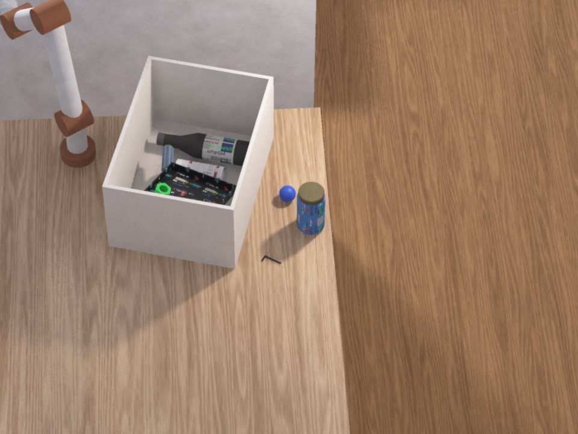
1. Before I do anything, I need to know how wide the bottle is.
0.06 m
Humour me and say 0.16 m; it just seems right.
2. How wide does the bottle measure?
0.06 m
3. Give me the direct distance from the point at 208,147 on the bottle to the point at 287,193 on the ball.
0.23 m
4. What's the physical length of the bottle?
0.22 m
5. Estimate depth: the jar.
4.59 m
